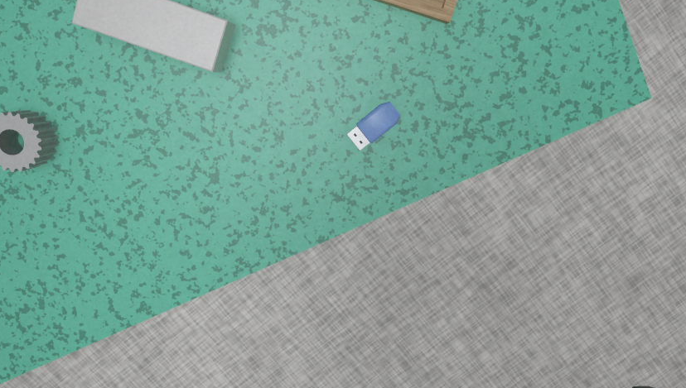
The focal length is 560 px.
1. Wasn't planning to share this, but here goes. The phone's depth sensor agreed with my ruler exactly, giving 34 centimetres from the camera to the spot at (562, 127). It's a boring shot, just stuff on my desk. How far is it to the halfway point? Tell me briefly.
Going by the figure you gave, it's 17 centimetres.
